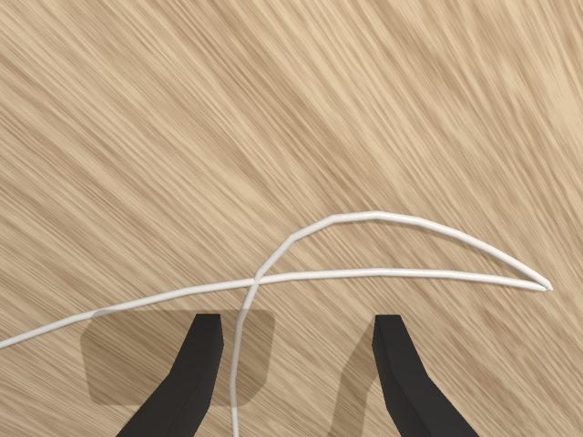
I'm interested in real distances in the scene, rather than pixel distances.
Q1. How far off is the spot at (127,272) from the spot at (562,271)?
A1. roughly 158mm

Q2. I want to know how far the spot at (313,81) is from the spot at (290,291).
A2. About 76mm, straight-line.

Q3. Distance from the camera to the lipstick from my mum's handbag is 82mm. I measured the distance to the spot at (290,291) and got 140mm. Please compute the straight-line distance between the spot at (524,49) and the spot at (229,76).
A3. I get 79mm.

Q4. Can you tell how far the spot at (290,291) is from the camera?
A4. That's given as 140mm.

